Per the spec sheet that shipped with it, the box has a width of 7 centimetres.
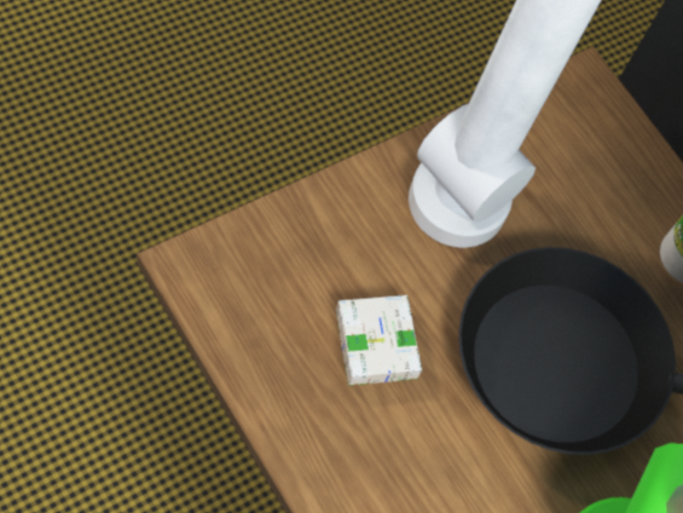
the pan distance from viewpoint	116 centimetres
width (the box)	7 centimetres
